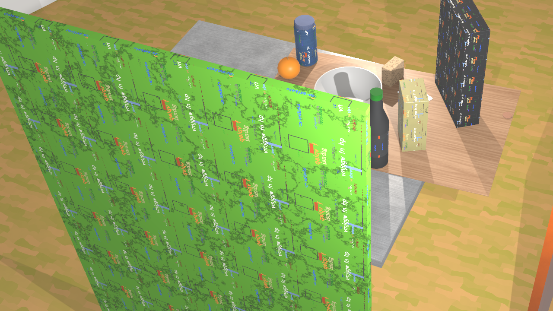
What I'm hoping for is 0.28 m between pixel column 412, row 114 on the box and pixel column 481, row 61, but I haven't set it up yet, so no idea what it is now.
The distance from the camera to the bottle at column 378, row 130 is 1.91 m.
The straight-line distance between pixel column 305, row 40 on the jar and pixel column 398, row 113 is 0.37 m.
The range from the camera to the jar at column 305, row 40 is 2.24 m.
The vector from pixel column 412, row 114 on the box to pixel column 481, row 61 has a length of 0.21 m.
